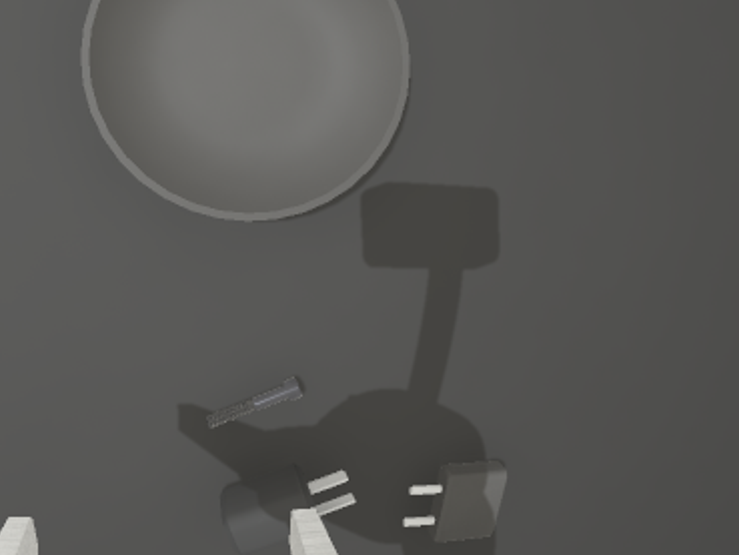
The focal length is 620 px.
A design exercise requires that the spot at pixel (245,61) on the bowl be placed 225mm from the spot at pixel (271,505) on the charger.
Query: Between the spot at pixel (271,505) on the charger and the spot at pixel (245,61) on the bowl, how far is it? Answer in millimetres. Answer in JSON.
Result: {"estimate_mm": 185}
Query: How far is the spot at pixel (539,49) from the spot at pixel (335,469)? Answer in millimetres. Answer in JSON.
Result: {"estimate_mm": 221}
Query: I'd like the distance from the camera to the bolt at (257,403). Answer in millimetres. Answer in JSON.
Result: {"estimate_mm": 261}
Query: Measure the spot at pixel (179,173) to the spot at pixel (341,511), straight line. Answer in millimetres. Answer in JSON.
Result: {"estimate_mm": 182}
